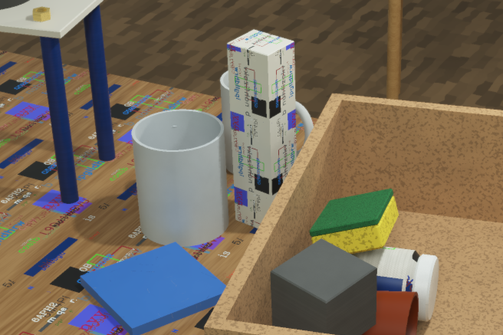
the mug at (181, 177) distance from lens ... 48 in
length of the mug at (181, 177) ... 5.4 in
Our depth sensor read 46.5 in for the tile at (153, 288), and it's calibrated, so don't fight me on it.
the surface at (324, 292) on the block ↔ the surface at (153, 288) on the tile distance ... 9.9 in
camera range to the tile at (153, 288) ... 46.5 in
